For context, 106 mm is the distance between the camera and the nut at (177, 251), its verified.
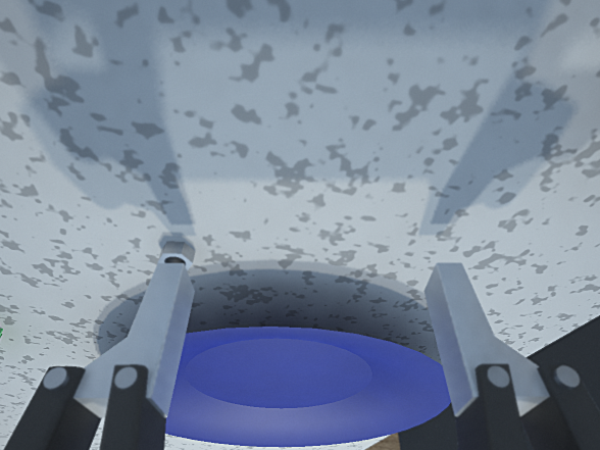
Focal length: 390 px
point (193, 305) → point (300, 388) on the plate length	81 mm
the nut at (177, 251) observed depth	106 mm
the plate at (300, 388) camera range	186 mm
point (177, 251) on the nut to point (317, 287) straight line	46 mm
